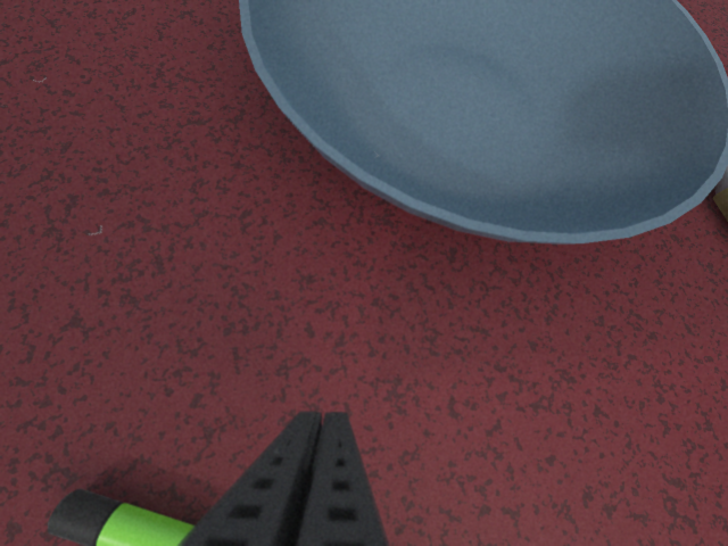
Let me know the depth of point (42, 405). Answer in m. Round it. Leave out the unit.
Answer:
0.1
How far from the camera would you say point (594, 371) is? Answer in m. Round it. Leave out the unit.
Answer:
0.13
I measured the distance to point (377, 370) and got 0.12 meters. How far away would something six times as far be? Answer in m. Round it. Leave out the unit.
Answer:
0.72
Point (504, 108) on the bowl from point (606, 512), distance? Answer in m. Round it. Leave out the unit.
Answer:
0.17
